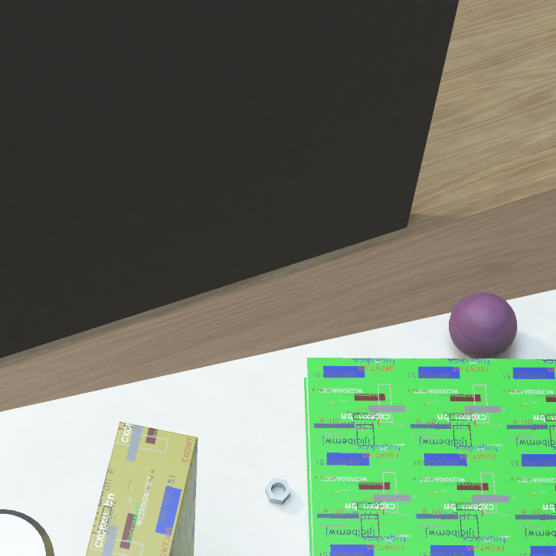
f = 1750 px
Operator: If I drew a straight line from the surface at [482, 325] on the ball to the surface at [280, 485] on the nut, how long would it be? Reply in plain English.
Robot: Measured point to point, the surface at [482, 325] on the ball and the surface at [280, 485] on the nut are 14.9 centimeters apart.
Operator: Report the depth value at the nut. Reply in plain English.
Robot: The nut has a depth from the camera of 100.1 centimeters.
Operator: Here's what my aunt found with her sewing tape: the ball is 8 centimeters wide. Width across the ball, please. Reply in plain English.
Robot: The width of the ball is 8 centimeters.
